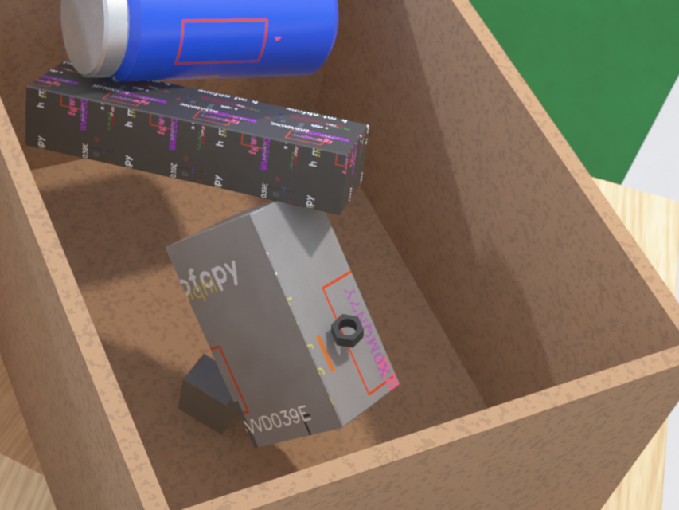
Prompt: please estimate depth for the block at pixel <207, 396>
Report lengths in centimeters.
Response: 82.5

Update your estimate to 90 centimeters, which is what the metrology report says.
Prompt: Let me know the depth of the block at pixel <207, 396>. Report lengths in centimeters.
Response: 90

